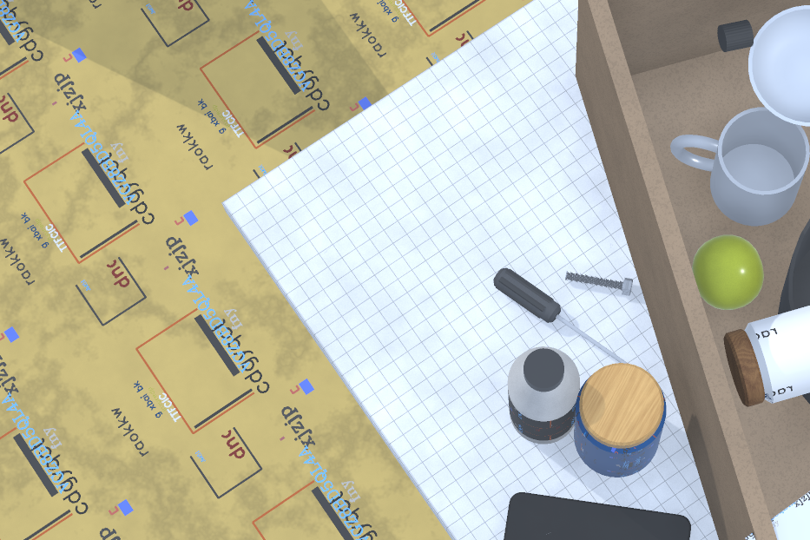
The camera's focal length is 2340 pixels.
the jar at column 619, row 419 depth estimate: 1.73 m
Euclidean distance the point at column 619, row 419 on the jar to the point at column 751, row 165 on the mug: 0.29 m
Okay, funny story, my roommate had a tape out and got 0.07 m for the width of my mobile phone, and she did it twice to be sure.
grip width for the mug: 0.08 m
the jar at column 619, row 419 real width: 0.07 m
